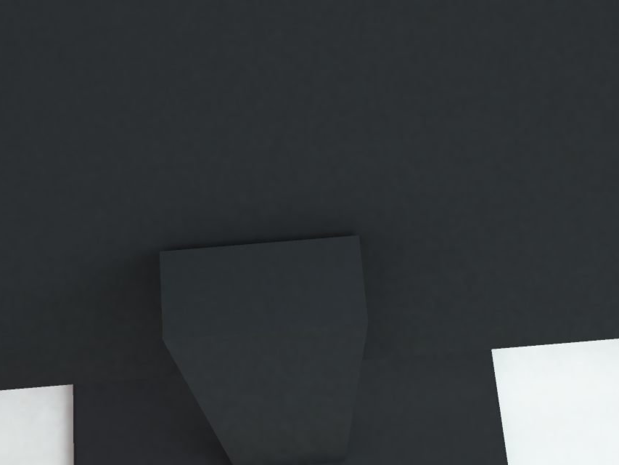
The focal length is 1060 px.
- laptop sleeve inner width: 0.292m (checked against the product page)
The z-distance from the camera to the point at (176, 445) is 0.542m.
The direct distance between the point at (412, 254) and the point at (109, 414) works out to 0.28m.
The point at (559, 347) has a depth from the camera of 0.568m.
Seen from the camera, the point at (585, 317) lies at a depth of 0.408m.
